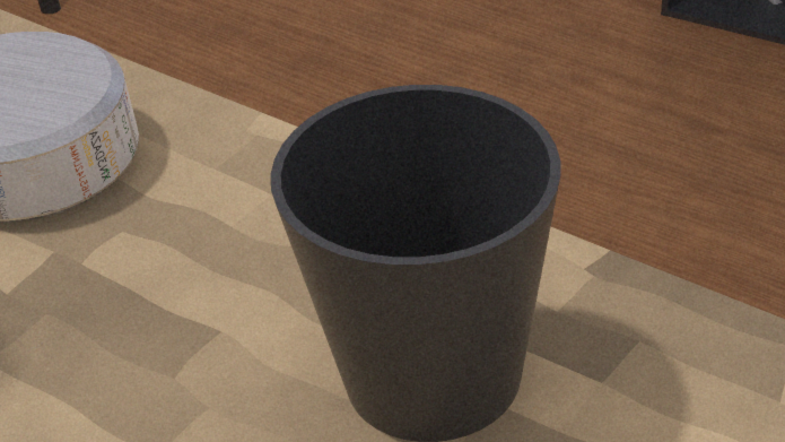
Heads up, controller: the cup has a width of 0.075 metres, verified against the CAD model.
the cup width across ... 0.075 metres
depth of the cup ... 0.442 metres
